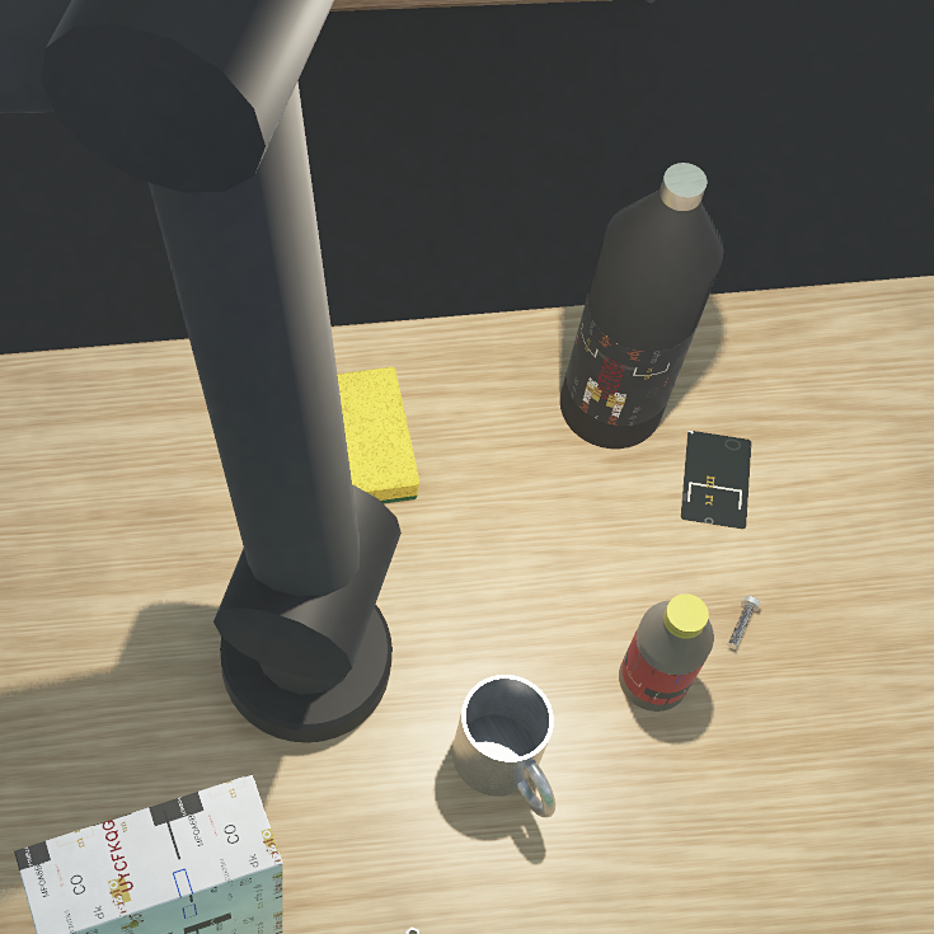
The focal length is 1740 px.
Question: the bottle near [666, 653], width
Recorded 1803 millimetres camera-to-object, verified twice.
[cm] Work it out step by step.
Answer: Distance ≈ 180.3 cm (as stated)
Edges: (635, 635), (701, 668)
Size in the image = √((701 - 635)² + (668 - 635)²) = 74 px
Physical size = distance × size in the image / focal length = 180.3 × 74 / 1740 = 7.7 cm
